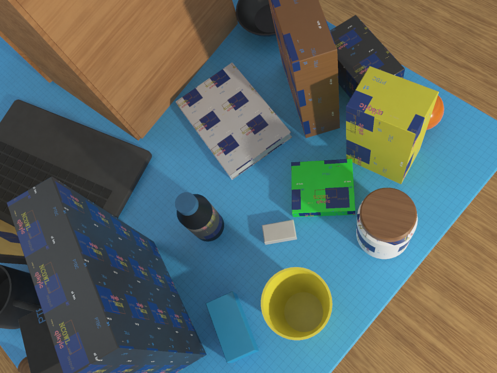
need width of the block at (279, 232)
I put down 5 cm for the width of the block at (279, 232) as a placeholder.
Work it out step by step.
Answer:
Distance ~ 71.4 cm
Opposite edges: (277, 222), (280, 241)
Apparent size = sqrt((280 - 277)**2 + (241 - 222)**2) = 19 px
Focal length ~ 470 px
Real size = distance * apparent size / focal length = 71.4 * 19 / 470 = 2.9 cm
